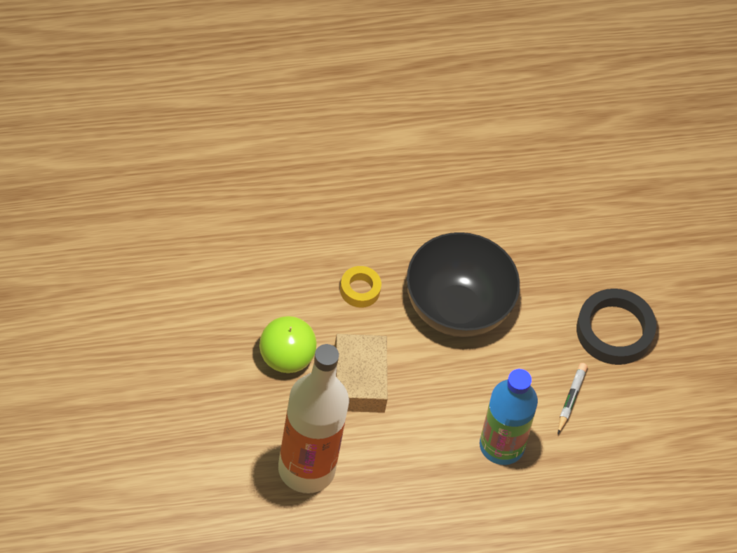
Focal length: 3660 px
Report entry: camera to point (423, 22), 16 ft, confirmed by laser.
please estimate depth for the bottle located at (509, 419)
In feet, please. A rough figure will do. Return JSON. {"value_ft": 15}
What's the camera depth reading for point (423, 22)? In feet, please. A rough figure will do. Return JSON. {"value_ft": 16}
